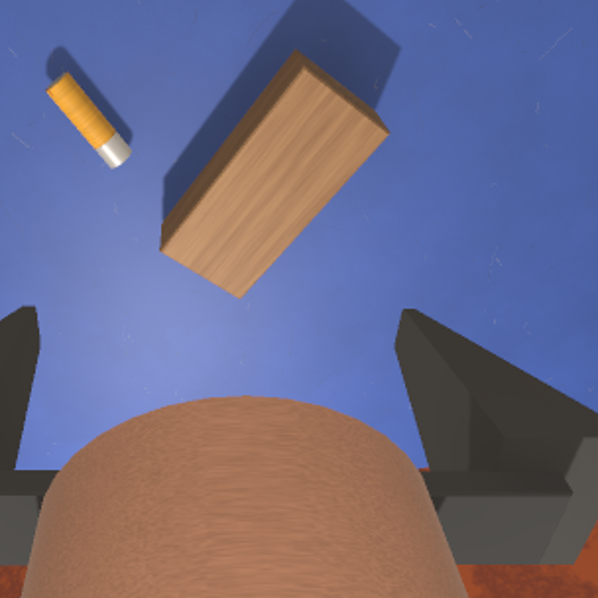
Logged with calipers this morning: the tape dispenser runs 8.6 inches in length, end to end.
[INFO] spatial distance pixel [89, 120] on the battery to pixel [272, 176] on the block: 3.7 inches
